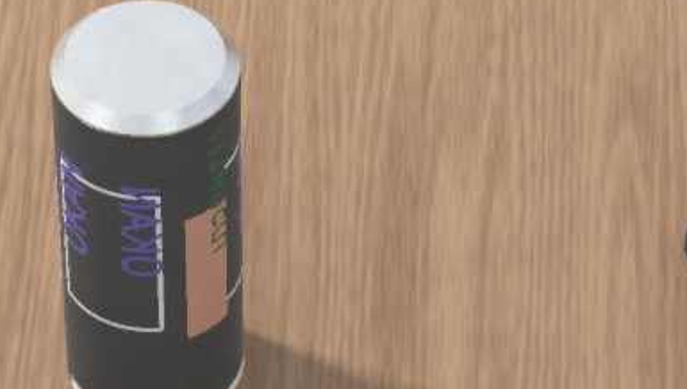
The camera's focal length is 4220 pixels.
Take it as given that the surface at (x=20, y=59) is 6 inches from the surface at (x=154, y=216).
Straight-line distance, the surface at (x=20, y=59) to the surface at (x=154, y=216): 6 inches.
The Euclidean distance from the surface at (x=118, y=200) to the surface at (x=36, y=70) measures 6 inches.
